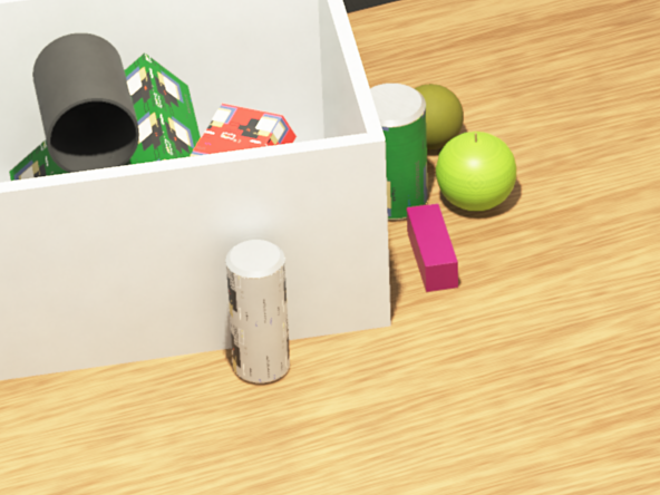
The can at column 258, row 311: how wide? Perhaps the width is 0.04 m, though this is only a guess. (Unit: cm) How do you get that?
Distance ~ 333.4 cm
Endpoints: (230, 313), (286, 310)
Apparent span = sqrt((286 - 230)**2 + (313 - 310)**2) = 56 px
Focal length ~ 3680 px
Physical span = distance * apparent span / focal length = 333.4 * 56 / 3680 = 5.1 cm
